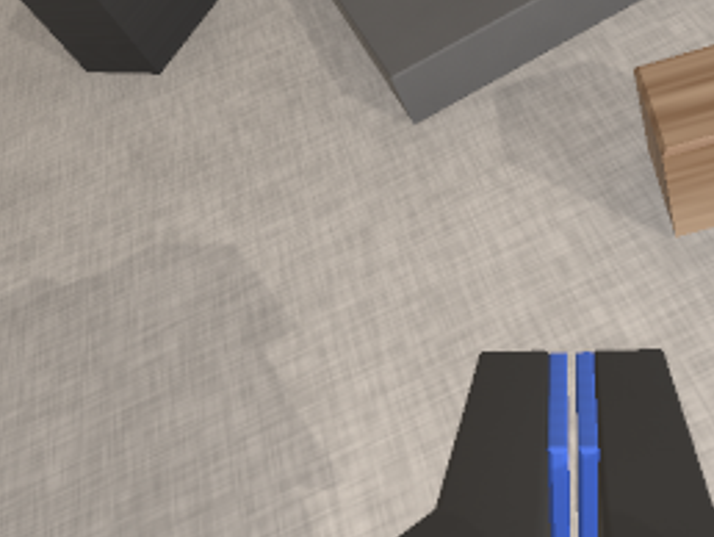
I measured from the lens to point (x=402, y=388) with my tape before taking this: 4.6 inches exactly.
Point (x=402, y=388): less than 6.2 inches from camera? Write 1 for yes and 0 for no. 1
